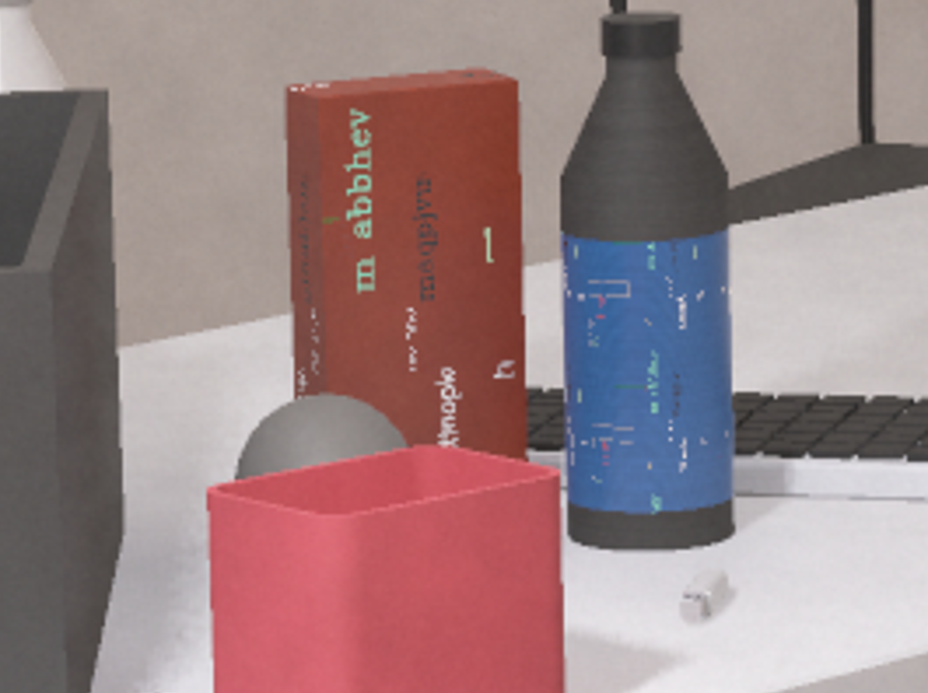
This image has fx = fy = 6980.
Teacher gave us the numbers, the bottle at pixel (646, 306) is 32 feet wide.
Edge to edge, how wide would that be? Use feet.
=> It looks closer to 0.2 feet, so I'd double-check that 32 feet.
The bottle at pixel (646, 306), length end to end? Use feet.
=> Roughly 0.7 feet.
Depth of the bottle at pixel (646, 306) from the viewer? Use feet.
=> Maybe 8.4 feet.
